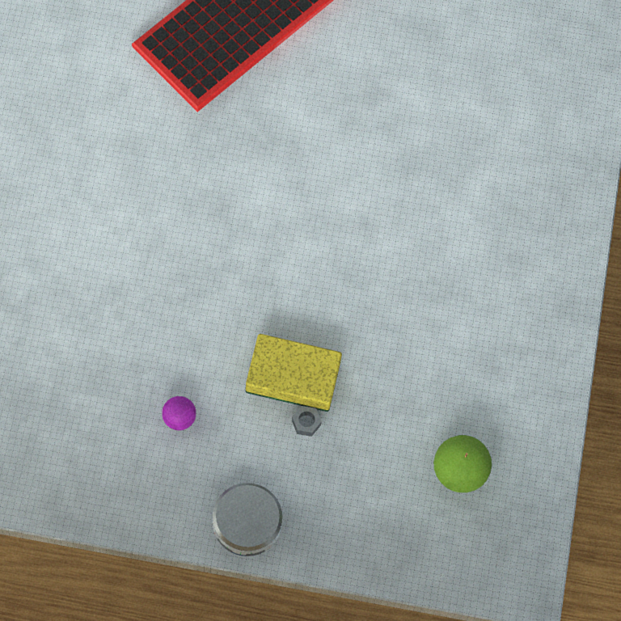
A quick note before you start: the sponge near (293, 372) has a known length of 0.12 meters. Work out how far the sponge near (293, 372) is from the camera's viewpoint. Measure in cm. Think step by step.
Physical span ≈ 12.0 cm (as stated)
Endpoints: (251, 362), (335, 382)
Apparent span = √((335 - 251)² + (382 - 362)²) = 86 px
Focal length ≈ 2130 px
Distance from the camera = focal length × physical span / apparent span = 2130 × 12.0 / 86 = 297.2 cm
